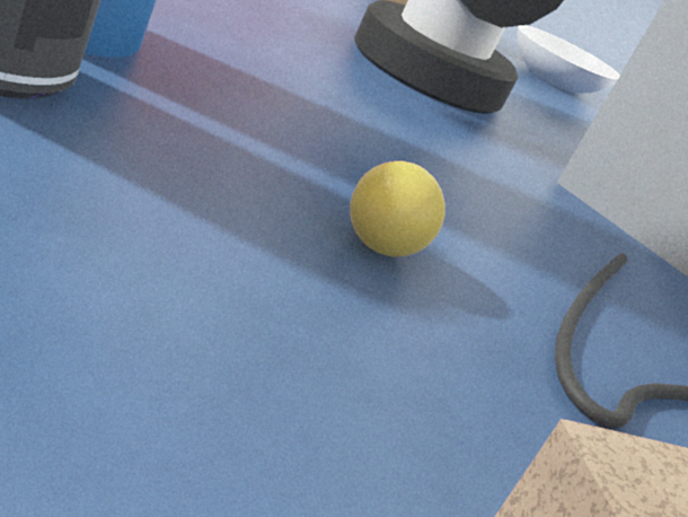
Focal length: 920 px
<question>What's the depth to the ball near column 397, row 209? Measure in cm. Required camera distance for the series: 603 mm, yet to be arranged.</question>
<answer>39.2 centimetres</answer>
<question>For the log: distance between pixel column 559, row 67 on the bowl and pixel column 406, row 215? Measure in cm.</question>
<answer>57.3 centimetres</answer>
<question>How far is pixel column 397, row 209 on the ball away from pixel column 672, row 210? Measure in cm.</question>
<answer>27.1 centimetres</answer>
